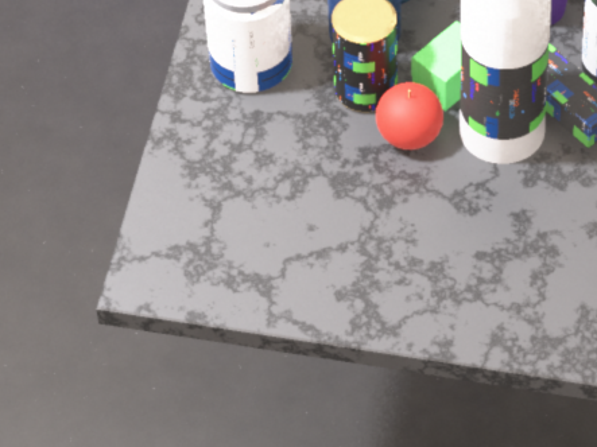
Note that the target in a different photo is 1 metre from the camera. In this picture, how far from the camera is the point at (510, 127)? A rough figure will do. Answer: The depth is 3 metres.
